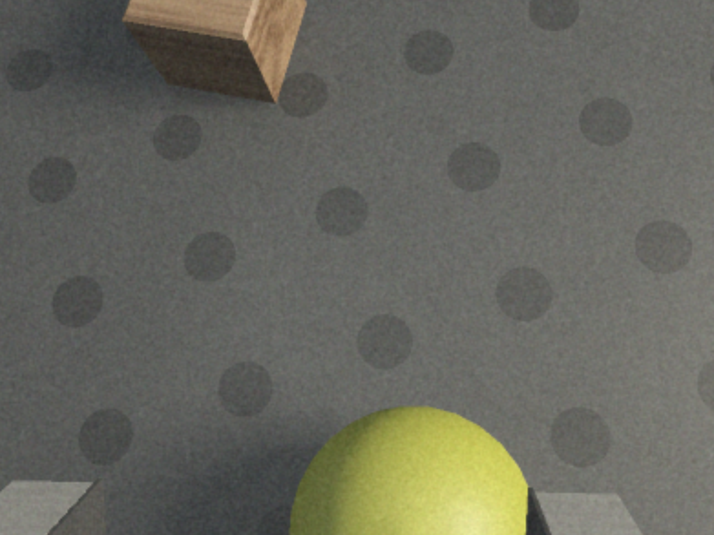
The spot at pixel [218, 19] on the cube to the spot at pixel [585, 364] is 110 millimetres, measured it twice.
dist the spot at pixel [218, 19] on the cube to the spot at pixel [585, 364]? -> 110 millimetres
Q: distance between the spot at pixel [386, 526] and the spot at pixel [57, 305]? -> approximately 106 millimetres
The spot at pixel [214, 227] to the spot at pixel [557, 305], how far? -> approximately 83 millimetres
